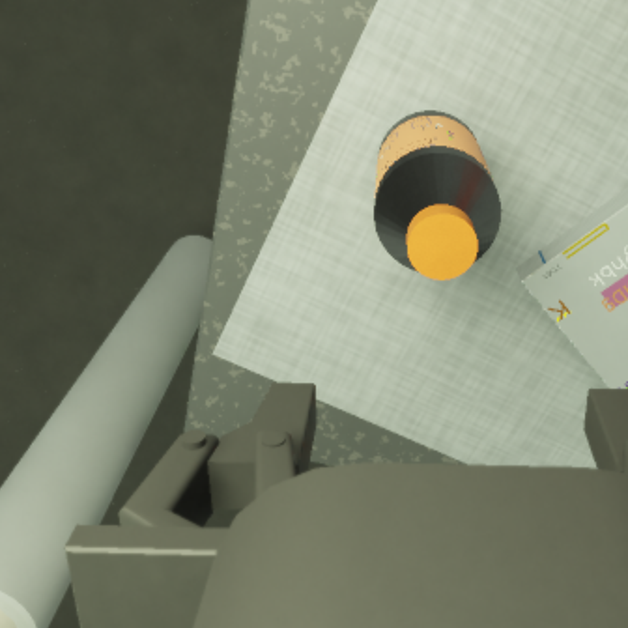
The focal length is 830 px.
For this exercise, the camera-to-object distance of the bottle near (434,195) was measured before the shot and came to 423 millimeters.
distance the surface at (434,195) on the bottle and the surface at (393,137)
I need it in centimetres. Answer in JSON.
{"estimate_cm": 10.7}
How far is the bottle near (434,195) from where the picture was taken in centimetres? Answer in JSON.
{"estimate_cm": 42.3}
